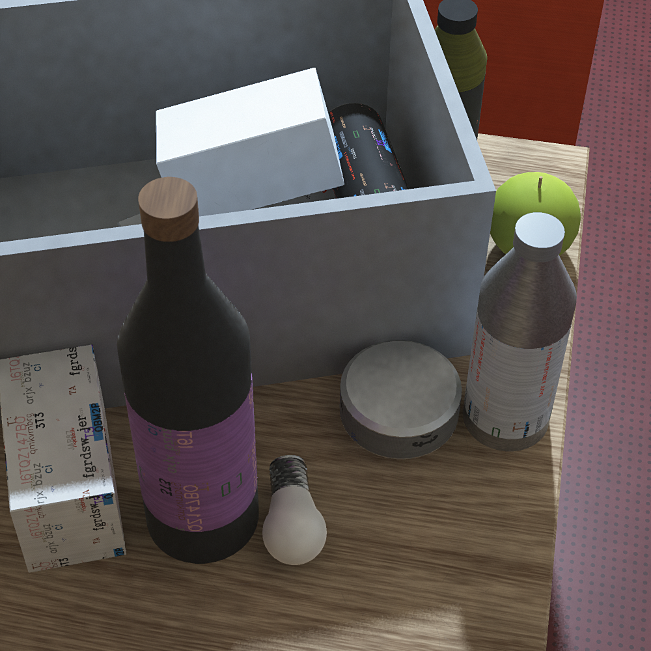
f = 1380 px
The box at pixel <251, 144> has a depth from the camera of 960 mm.
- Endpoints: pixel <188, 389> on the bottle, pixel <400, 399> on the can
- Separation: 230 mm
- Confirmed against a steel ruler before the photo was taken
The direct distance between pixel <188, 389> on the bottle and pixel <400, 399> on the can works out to 230 mm.
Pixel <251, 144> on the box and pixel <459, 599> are 342 mm apart.
